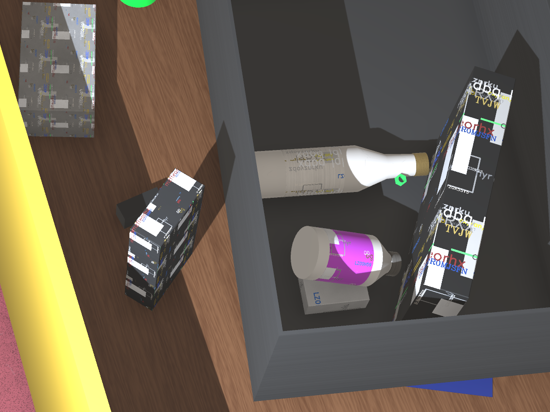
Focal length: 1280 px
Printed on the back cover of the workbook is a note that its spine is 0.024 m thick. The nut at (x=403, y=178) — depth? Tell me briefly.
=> It's roughly 1.65 m from the lens.
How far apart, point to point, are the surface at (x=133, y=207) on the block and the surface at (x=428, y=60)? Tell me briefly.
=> Approximately 0.48 m.
